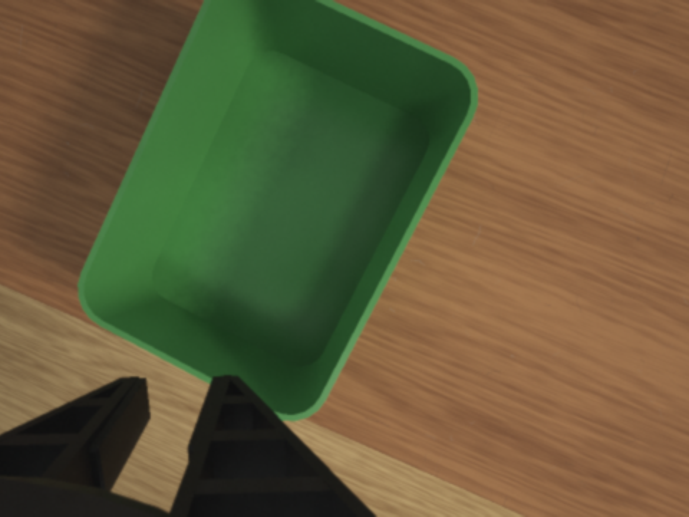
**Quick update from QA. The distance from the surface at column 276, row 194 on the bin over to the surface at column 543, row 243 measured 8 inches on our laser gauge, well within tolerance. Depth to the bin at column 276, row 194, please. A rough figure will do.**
11 inches.

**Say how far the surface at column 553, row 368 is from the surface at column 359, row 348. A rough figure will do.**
6 inches.

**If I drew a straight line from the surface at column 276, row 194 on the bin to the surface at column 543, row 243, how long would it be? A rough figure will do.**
8 inches.

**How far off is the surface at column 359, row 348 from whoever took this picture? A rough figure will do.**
11 inches.

